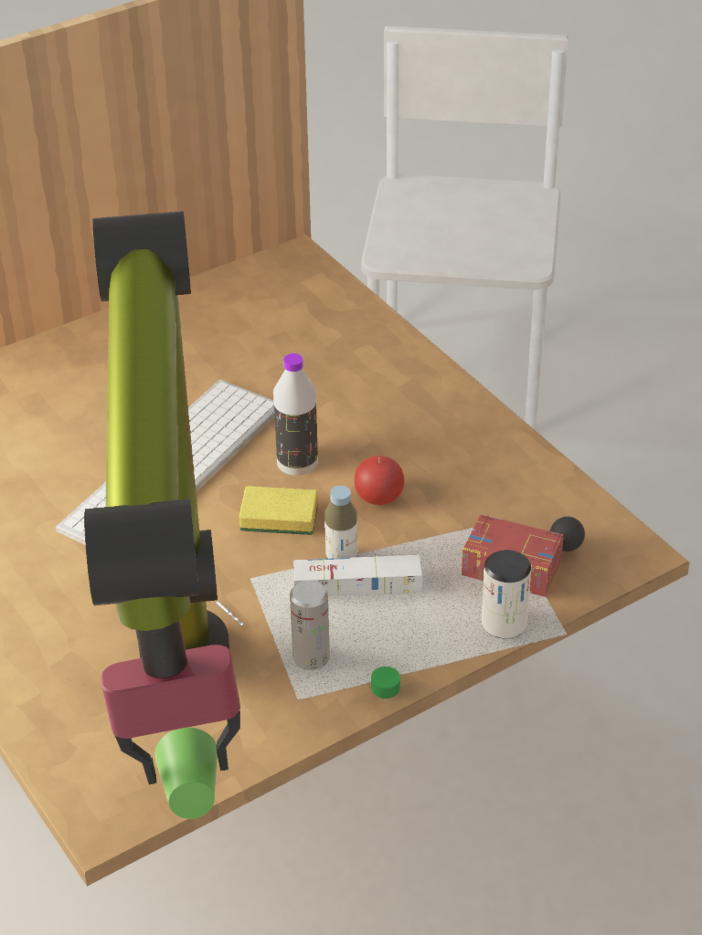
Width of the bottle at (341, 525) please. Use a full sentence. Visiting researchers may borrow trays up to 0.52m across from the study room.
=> The width across the bottle at (341, 525) works out to 0.05m.
